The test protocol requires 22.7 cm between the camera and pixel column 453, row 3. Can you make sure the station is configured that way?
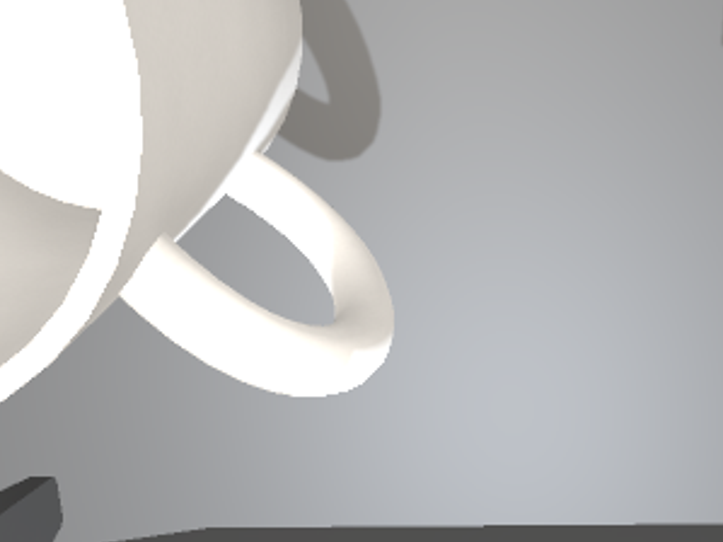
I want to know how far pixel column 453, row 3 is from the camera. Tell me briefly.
The depth of pixel column 453, row 3 is 19.5 cm.
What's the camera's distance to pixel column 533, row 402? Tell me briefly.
The camera is separated from pixel column 533, row 402 by 21.9 cm.
